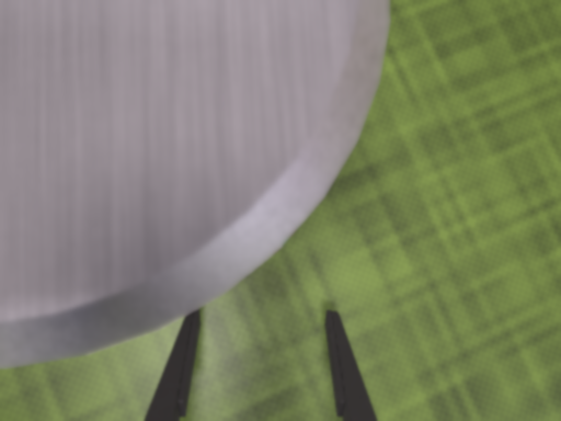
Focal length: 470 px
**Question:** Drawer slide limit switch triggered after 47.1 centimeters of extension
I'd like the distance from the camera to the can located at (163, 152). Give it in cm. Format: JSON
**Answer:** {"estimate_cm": 3.9}

